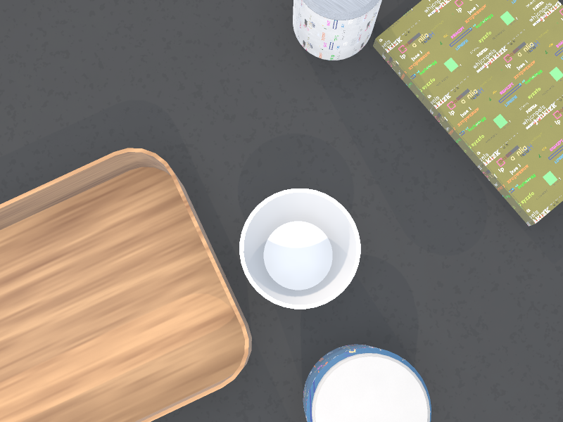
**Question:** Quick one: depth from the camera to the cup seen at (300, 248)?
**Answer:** 32.6 in

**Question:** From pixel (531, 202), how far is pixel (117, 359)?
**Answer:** 13.8 in

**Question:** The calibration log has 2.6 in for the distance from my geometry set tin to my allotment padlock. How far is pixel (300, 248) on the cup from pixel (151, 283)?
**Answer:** 4.8 in

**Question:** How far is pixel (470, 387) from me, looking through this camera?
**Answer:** 32.3 in

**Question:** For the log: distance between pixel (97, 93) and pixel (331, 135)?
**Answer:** 7.6 in

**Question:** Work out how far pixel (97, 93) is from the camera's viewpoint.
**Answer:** 33.3 in

